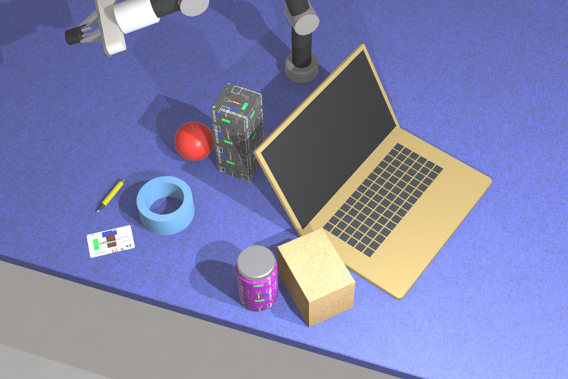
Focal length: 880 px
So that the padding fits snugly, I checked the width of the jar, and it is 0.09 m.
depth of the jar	1.97 m.
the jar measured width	0.09 m.
